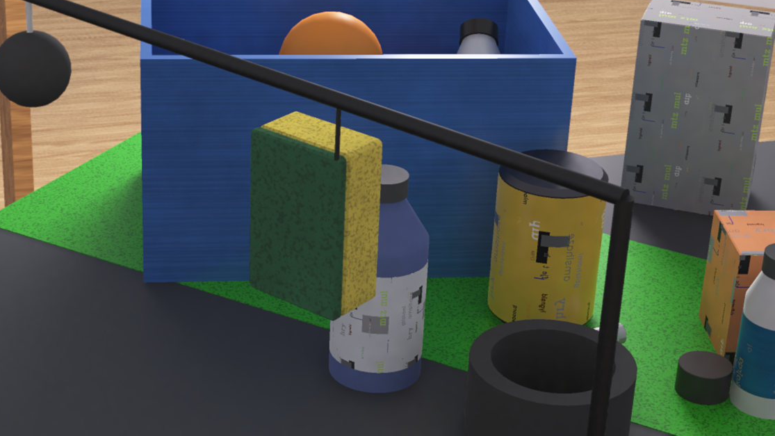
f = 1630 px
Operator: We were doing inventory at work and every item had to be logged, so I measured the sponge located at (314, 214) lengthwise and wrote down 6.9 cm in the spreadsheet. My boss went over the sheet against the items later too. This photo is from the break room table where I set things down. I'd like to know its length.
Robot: 6.9 cm
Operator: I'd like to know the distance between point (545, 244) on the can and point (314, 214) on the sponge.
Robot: 23.7 cm
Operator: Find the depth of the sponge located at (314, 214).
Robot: 57.2 cm
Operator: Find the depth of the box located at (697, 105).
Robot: 91.4 cm
